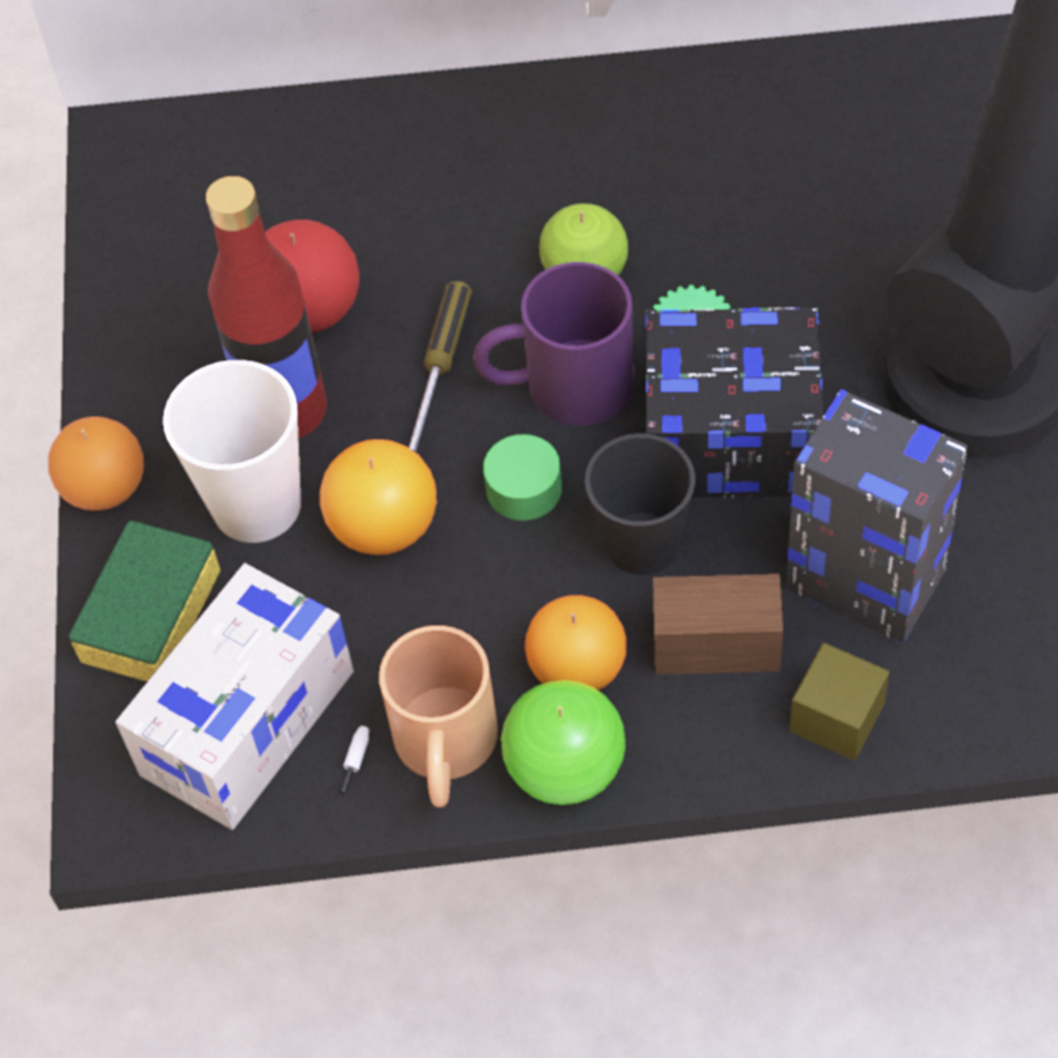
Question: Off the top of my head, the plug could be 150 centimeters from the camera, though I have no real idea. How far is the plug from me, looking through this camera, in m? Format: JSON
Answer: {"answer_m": 1.47}

